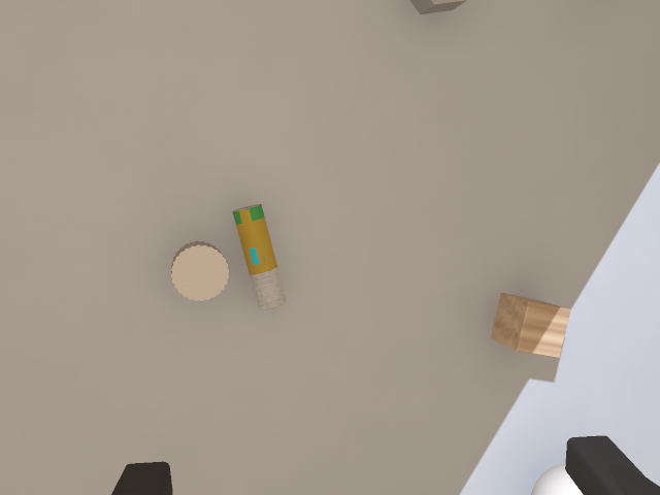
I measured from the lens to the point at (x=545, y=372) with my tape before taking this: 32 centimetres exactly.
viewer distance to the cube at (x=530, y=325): 28 centimetres.
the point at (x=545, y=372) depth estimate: 32 centimetres.
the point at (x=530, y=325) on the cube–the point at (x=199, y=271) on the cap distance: 16 centimetres.
